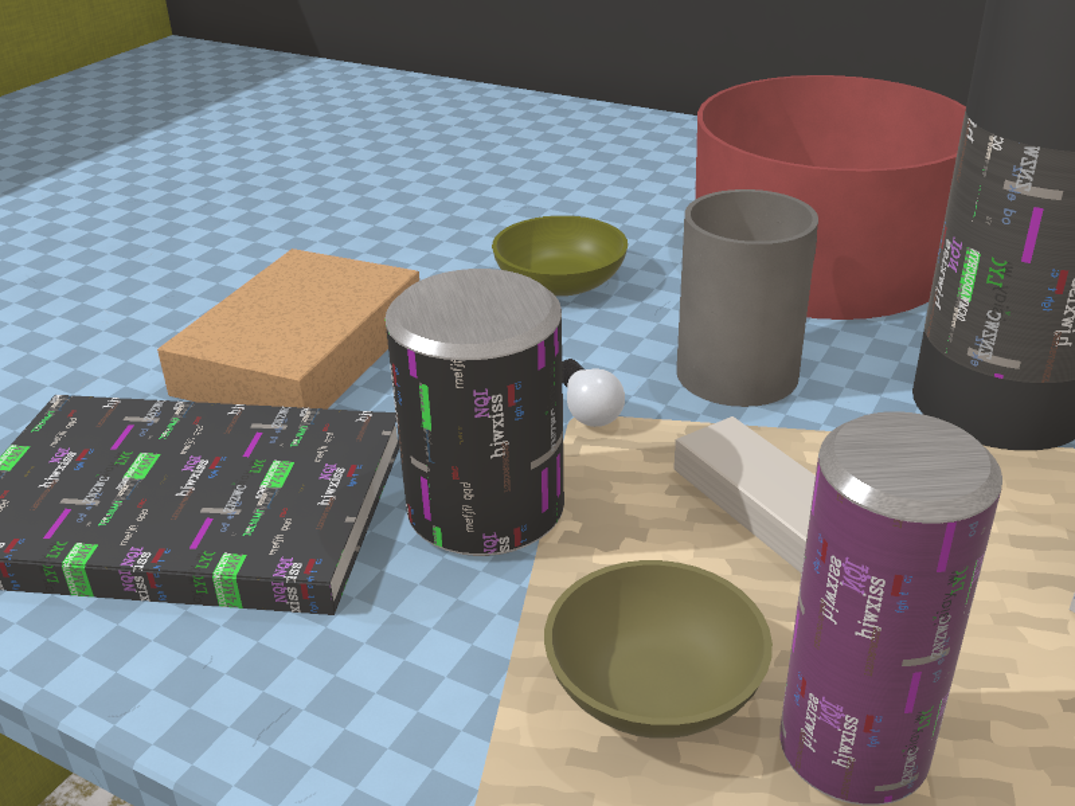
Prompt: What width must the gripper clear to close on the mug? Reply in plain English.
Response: About 6 cm.

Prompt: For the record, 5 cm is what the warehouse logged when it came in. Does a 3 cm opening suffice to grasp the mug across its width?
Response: no

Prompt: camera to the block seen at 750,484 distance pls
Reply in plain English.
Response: The camera is 39 cm from the block seen at 750,484.

